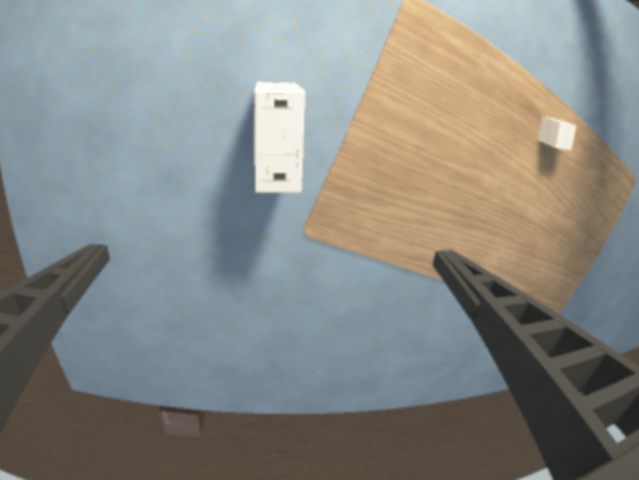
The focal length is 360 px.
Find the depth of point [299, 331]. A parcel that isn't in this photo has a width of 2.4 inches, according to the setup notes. 18.8 inches
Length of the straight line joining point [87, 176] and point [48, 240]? 4.5 inches
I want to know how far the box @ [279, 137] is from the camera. 9.9 inches
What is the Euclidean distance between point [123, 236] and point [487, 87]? 17.9 inches
